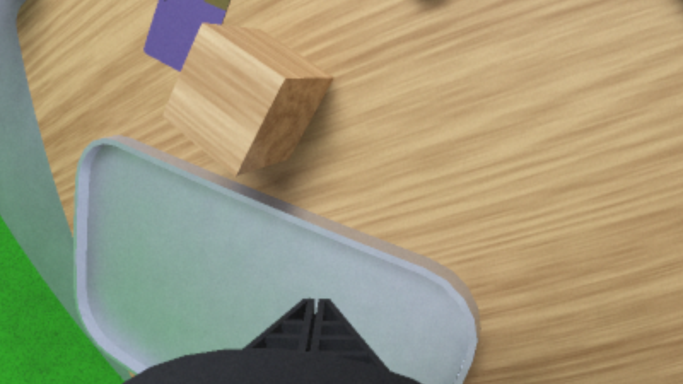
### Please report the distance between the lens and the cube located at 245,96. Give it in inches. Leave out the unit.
8.6

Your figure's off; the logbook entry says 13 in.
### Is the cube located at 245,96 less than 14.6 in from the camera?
yes

